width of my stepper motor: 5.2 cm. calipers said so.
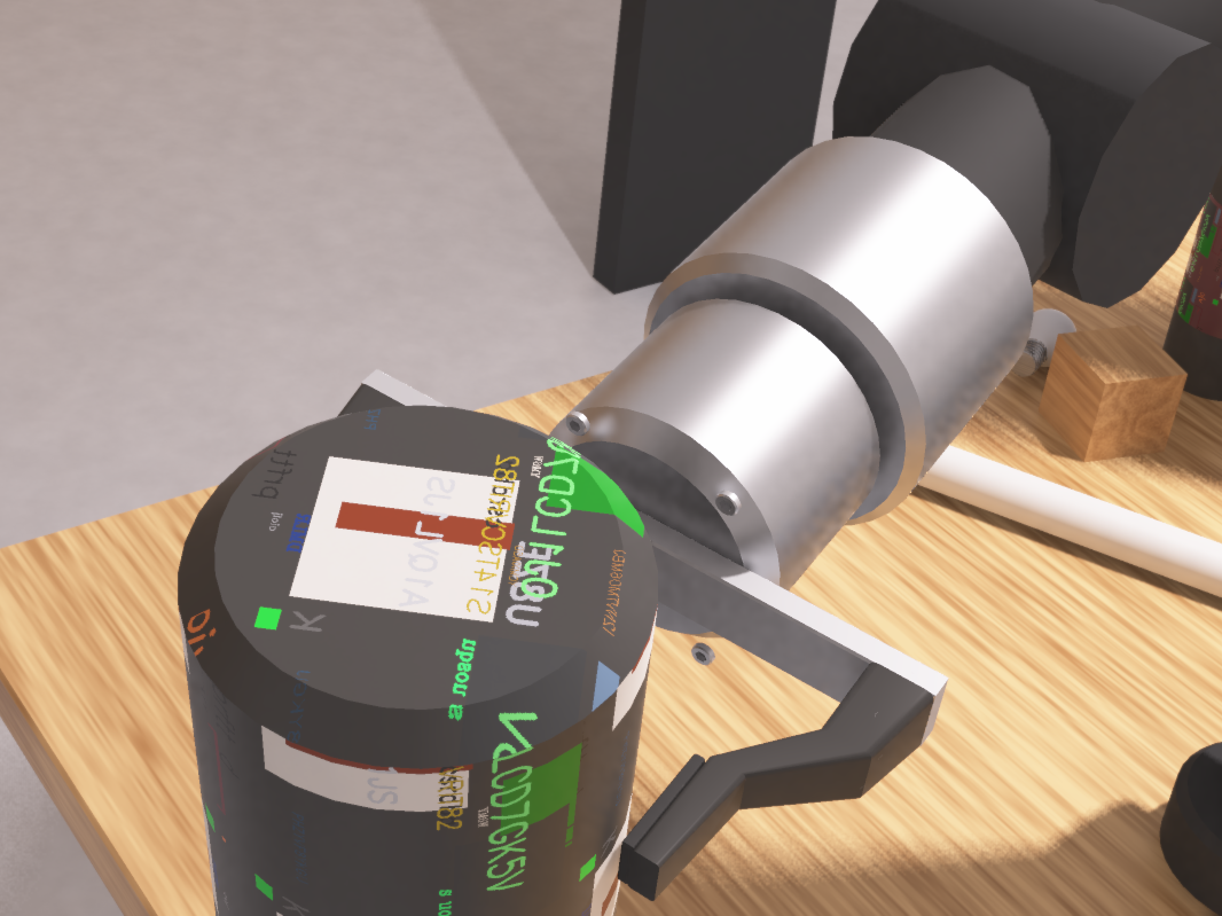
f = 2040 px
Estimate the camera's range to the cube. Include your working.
Physical size ≈ 7.1 cm
Endpoints: (1046, 377), (1175, 410)
Size in the image = √((1175 - 1046)² + (410 - 377)²) = 133 px
Distance = focal length × physical size / size in the image = 2040 × 7.1 / 133 = 108.9 cm
